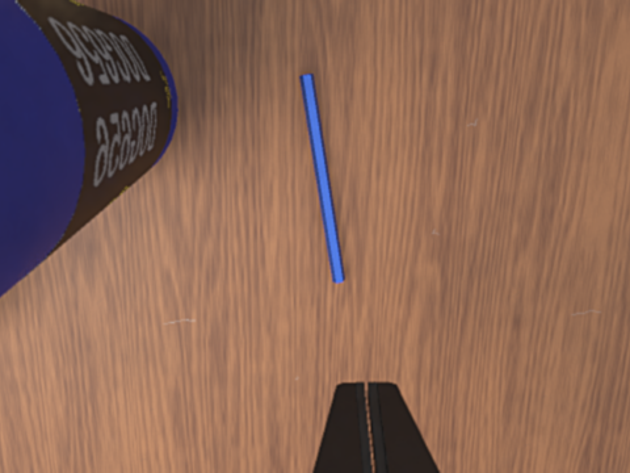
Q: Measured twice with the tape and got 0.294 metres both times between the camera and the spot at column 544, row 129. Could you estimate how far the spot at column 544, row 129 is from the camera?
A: 0.294 metres
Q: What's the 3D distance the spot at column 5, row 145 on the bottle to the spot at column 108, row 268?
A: 0.204 metres
